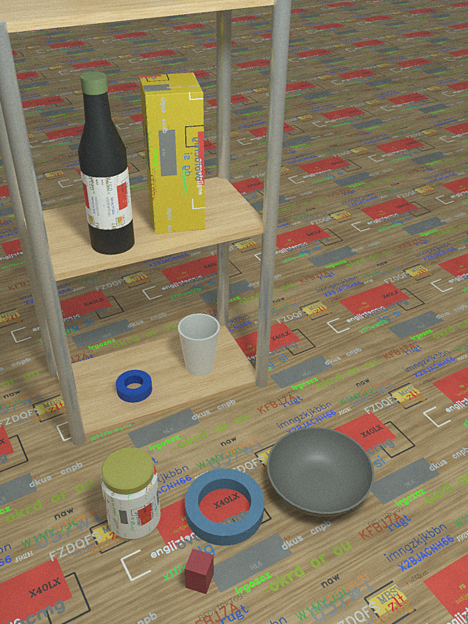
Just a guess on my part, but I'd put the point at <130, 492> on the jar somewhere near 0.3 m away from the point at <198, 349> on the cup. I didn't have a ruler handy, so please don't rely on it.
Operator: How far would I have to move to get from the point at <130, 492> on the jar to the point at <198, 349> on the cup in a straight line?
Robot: 0.315 m
